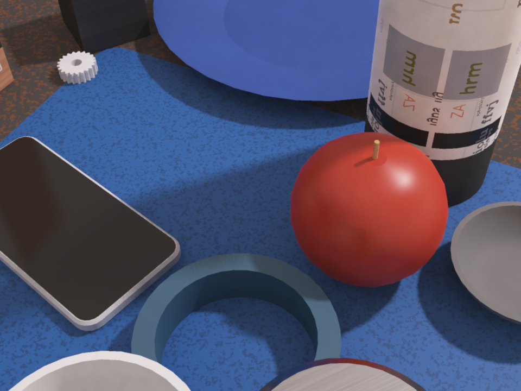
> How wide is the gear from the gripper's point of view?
2.7 cm.
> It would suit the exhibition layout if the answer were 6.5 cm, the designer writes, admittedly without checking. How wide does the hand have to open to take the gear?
2.7 cm.
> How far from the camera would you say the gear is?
49 cm.
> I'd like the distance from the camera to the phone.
38.6 cm.
